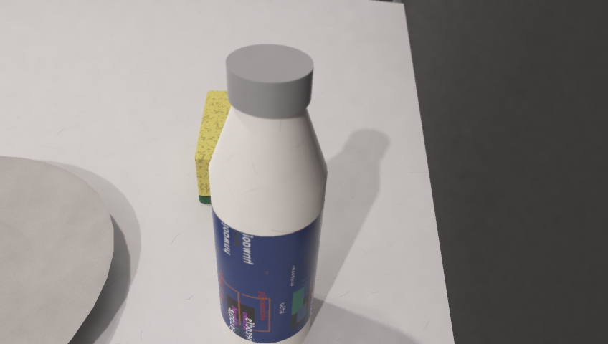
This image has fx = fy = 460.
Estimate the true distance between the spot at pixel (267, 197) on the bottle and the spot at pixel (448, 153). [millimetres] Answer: 179mm.
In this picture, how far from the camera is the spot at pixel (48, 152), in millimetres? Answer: 353mm.
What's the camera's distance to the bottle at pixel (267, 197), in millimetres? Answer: 166mm.
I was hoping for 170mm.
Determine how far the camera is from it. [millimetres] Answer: 166mm.
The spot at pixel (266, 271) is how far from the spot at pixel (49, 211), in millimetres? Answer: 176mm.
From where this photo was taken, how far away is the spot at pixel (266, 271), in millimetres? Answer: 190mm.
